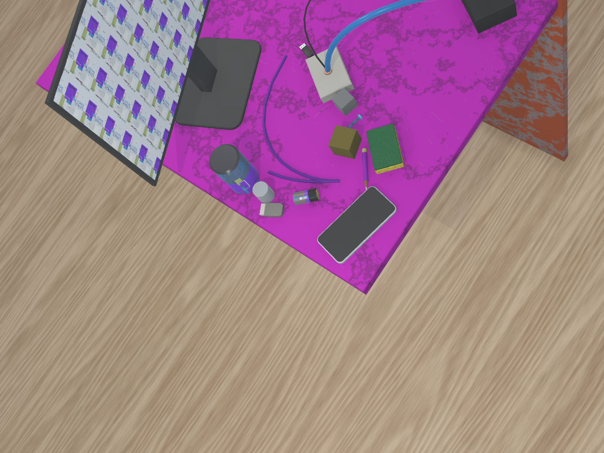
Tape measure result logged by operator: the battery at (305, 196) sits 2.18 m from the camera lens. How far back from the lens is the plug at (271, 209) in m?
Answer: Approx. 2.22 m
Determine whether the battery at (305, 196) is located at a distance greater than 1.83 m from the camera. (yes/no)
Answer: Yes
